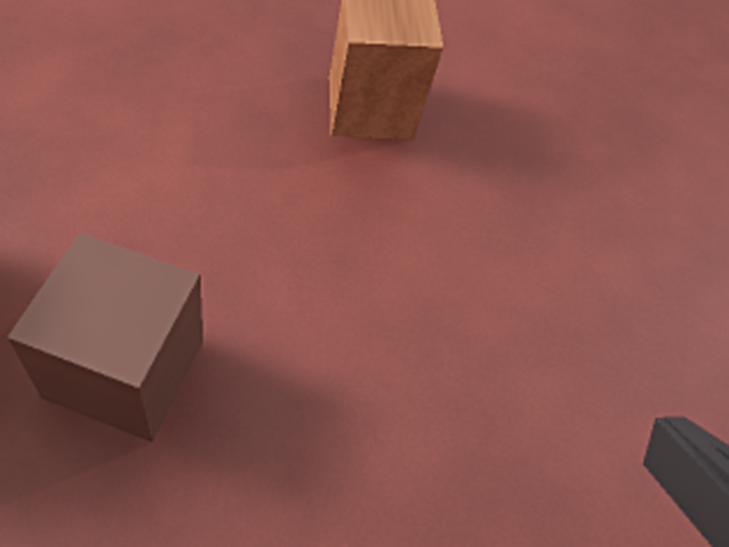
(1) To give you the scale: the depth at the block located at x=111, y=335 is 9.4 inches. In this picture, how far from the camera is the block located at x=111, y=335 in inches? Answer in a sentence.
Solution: Seen from the camera, the block located at x=111, y=335 lies at a depth of 9.4 inches.
